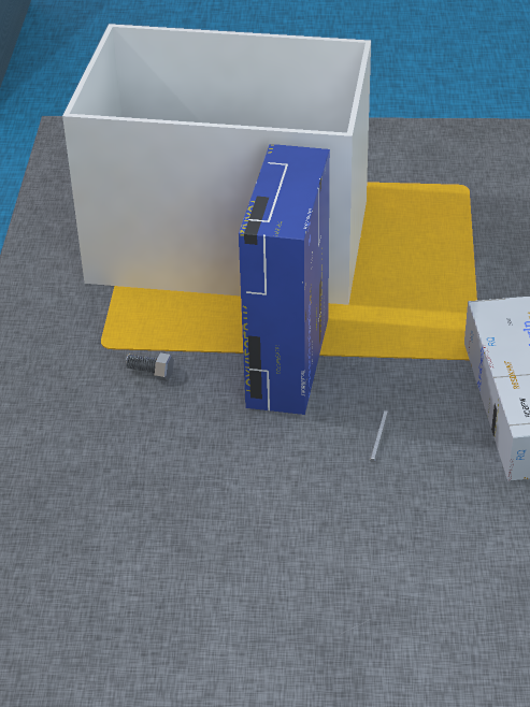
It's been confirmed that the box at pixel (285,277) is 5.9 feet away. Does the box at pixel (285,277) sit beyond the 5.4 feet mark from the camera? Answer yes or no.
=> yes
